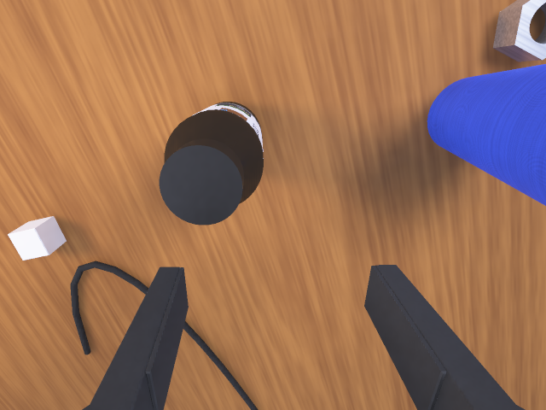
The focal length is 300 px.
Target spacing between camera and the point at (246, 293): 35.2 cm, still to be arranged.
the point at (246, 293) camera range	25.7 cm
